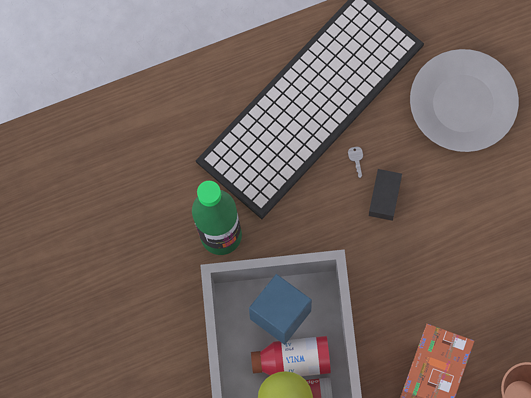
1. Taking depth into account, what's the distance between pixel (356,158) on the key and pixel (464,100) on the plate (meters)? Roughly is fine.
0.2
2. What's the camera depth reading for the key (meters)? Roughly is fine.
2.1
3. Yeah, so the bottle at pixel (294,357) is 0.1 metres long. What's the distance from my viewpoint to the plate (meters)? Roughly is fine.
2
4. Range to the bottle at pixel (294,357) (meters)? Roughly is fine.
1.8
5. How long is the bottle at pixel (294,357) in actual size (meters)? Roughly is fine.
0.1
